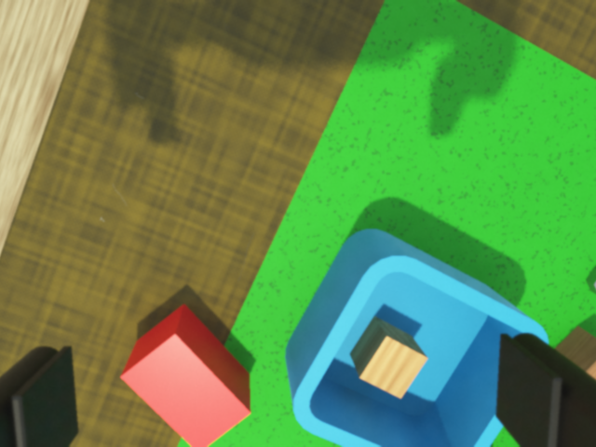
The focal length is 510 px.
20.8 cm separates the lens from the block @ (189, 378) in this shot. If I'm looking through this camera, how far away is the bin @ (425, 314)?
24.5 cm
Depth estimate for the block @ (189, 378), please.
20.8 cm
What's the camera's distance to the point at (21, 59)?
68.6 cm
